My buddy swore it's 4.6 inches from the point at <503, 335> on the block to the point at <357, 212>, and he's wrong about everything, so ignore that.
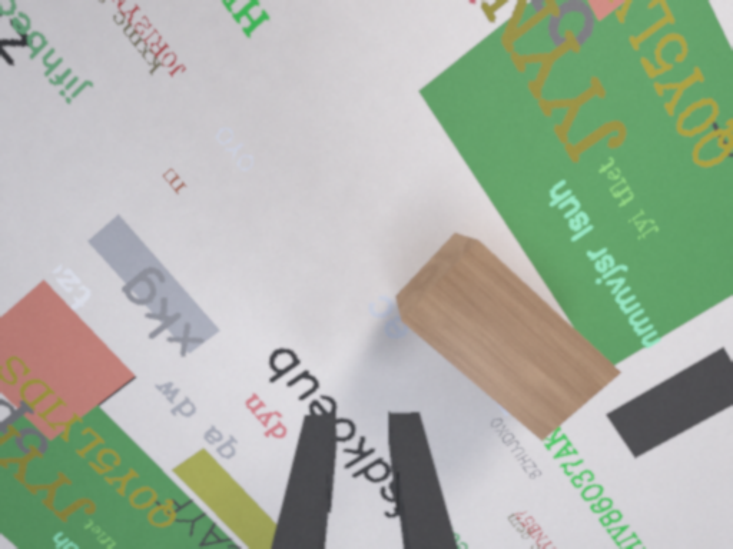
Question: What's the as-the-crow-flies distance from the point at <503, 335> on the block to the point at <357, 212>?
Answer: 2.5 inches.

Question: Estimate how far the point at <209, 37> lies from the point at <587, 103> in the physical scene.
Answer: 5.1 inches.

